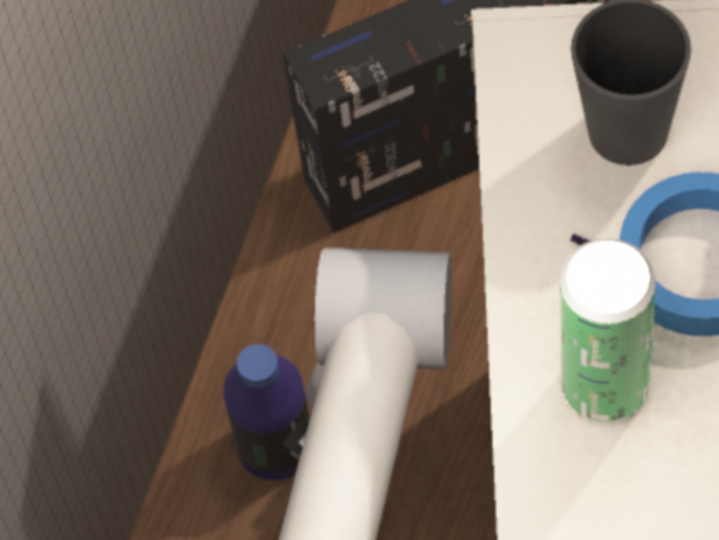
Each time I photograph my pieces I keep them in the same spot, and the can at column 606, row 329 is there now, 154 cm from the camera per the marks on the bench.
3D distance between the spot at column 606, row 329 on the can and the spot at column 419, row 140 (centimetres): 73
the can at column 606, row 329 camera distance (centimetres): 154
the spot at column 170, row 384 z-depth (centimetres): 285
